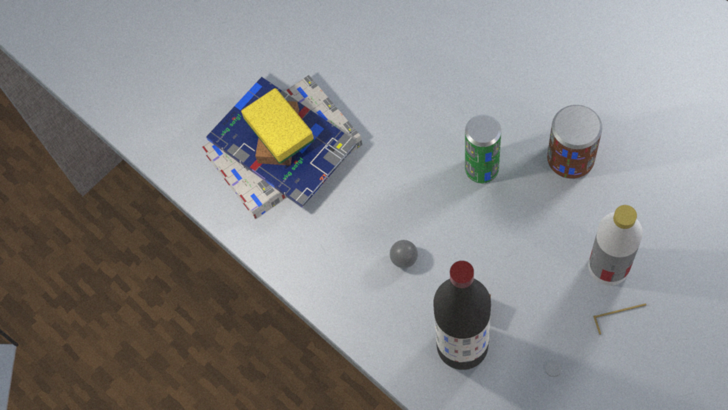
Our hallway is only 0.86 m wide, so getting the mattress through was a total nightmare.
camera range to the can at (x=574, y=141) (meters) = 1.65
